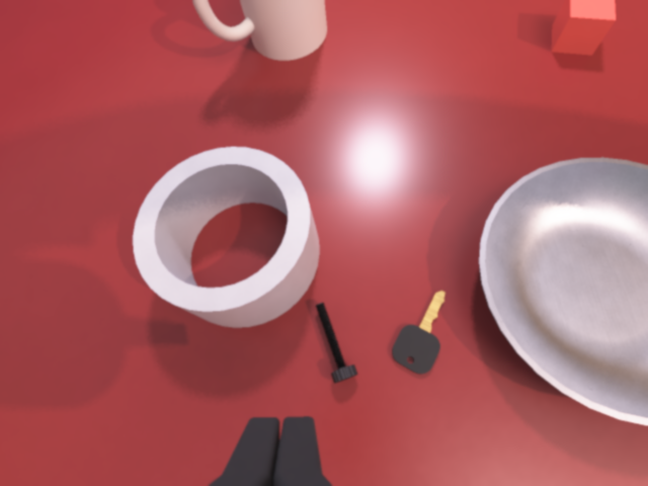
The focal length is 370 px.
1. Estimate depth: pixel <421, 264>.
About 23.6 centimetres.
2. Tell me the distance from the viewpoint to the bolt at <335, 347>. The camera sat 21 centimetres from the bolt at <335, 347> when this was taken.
21 centimetres.
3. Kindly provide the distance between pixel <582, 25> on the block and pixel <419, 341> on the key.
About 25.2 centimetres.
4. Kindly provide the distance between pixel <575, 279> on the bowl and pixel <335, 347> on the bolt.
About 14.5 centimetres.
